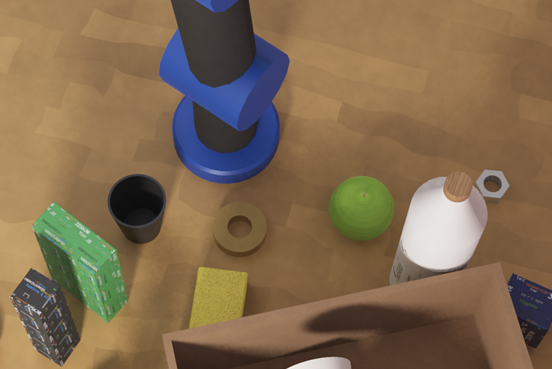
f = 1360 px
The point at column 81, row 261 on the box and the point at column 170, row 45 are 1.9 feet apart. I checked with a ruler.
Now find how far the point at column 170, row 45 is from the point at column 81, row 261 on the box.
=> 1.9 feet
